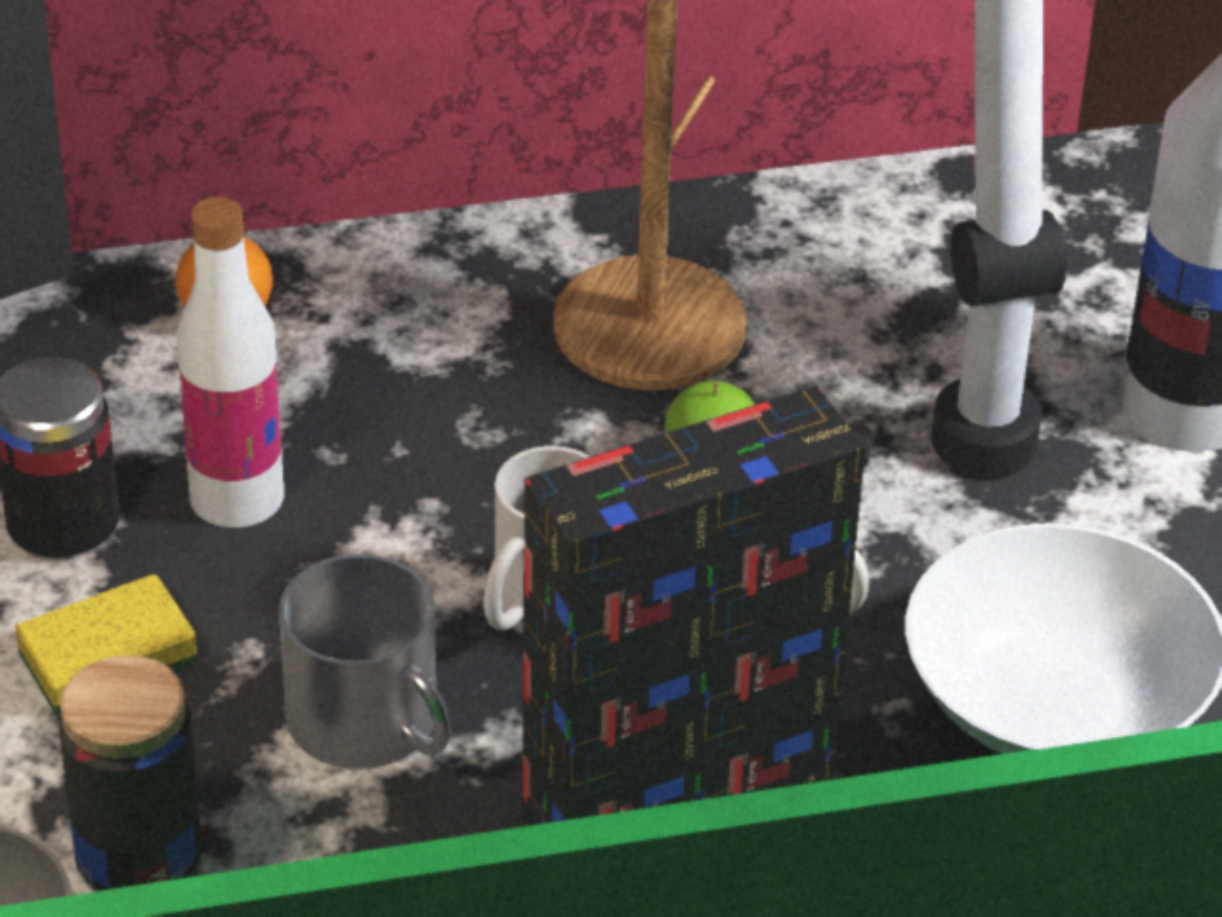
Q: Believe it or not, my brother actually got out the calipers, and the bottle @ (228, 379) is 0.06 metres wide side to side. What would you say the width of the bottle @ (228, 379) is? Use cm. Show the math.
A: Physical size ≈ 6.0 cm (from the question)
So the width is 6.0 cm.
